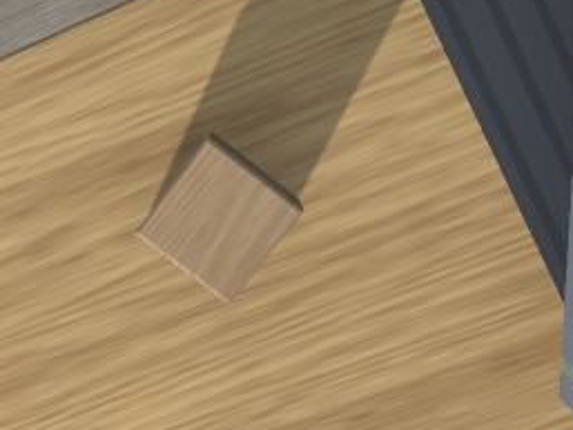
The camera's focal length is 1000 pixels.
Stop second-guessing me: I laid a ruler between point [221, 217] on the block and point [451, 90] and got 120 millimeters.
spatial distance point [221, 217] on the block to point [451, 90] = 120 millimeters
